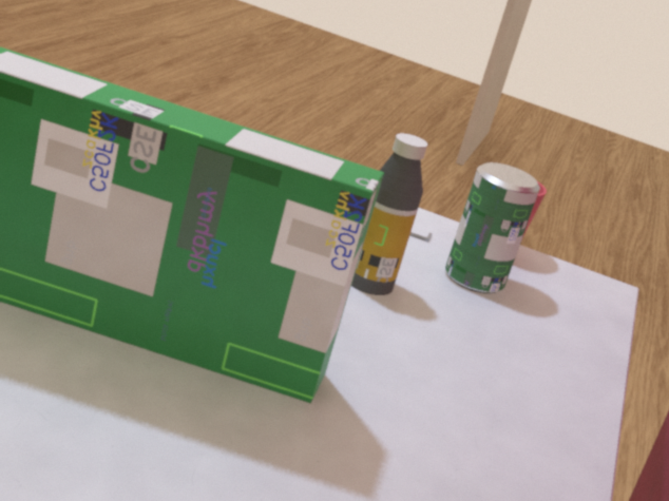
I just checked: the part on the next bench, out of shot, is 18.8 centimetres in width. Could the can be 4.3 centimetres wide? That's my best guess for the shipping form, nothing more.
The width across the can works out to 6.4 centimetres.
